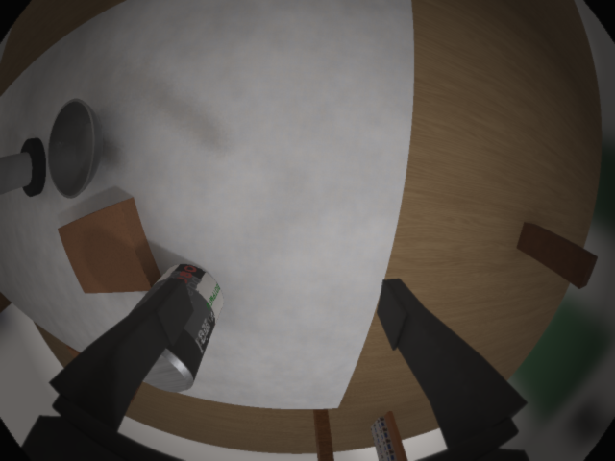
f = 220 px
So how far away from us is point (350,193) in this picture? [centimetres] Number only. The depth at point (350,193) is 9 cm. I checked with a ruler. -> 9
